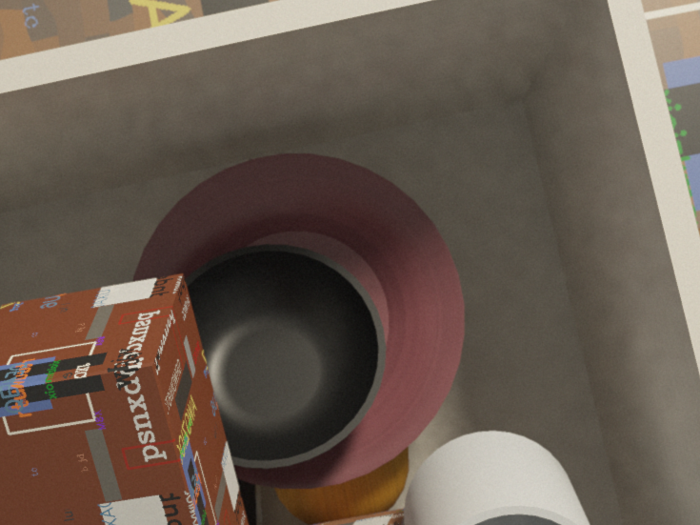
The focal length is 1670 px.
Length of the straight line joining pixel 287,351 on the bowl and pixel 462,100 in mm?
147
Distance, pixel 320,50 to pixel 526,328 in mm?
222
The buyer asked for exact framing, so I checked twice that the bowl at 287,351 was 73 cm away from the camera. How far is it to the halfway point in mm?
365
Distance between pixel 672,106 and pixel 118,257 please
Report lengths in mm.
284
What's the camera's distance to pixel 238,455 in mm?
691
